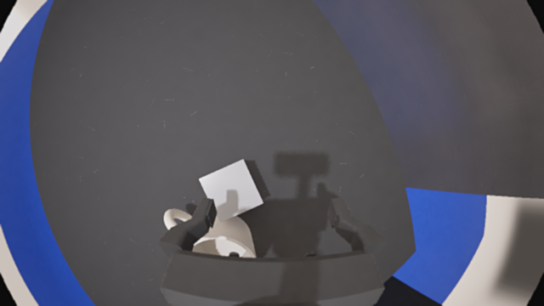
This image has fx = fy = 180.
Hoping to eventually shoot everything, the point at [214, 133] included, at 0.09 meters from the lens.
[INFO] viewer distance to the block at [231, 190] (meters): 0.17
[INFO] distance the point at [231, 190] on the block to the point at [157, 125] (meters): 0.13
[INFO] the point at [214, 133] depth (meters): 0.21
